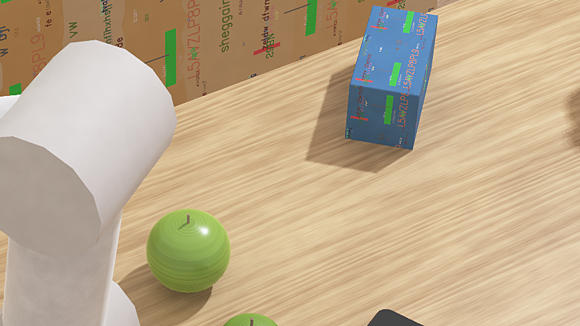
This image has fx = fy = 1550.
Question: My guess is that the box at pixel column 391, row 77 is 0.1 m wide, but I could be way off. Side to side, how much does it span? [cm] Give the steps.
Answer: Depth ≈ 152.2 cm
Edges: (354, 70), (427, 83)
Apparent span = √((427 - 354)² + (83 - 70)²) = 74 px
Real span = depth · apparent span / focal length = 152.2 · 74 / 1550 = 7.3 cm
